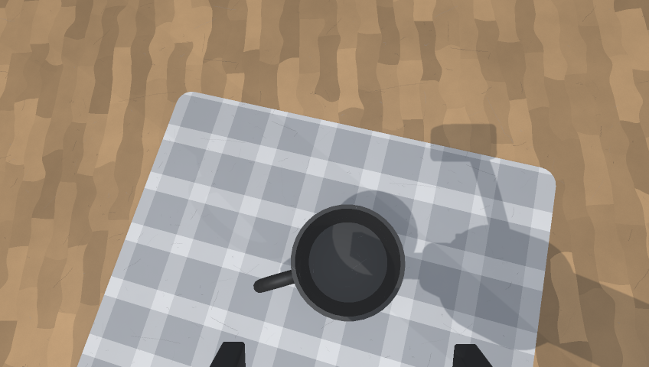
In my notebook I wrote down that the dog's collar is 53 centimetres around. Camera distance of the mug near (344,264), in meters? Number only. 0.313
